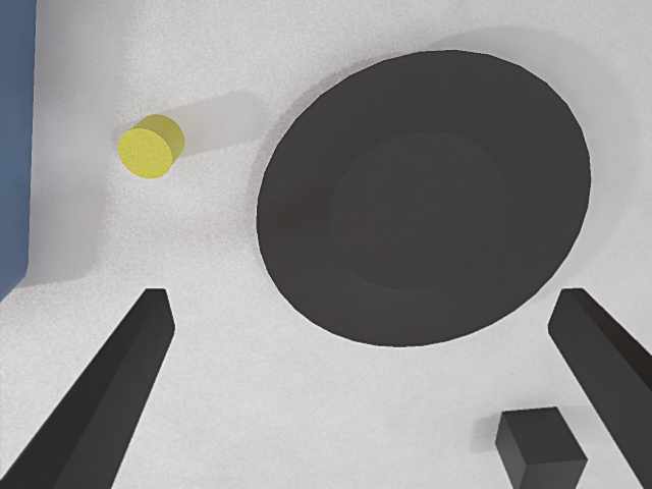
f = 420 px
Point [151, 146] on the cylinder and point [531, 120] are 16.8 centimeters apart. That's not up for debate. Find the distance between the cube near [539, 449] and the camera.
roughly 29 centimeters
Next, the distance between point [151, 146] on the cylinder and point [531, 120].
16.8 centimeters
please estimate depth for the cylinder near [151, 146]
roughly 17.7 centimeters
